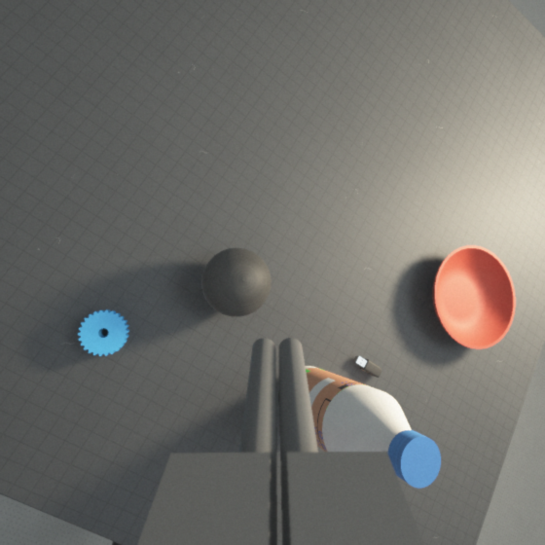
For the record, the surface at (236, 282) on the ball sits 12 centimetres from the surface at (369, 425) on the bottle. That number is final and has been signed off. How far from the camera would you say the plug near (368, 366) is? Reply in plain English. 31.6 centimetres.
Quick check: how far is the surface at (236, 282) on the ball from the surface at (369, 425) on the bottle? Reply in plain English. I get 12 centimetres.
